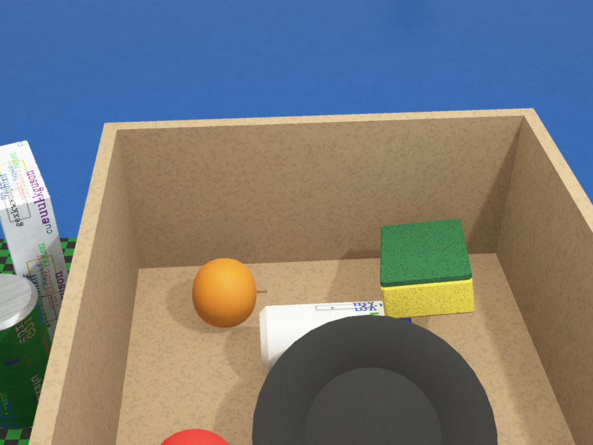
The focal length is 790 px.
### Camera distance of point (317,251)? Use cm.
81.7 cm

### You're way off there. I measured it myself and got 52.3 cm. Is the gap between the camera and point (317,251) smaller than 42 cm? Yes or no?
no

